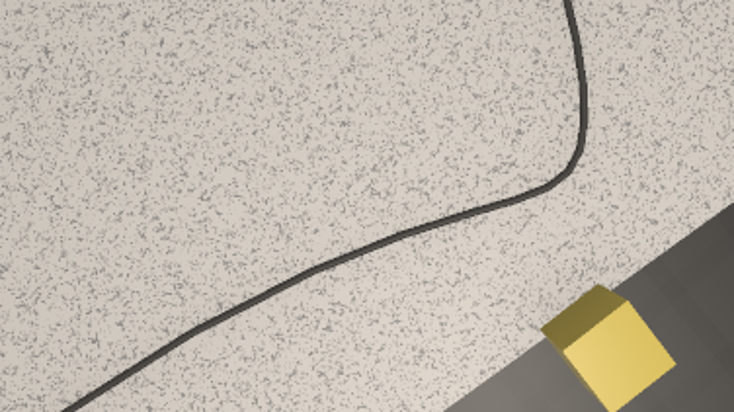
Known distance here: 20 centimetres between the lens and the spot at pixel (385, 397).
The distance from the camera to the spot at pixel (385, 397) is 20 centimetres.
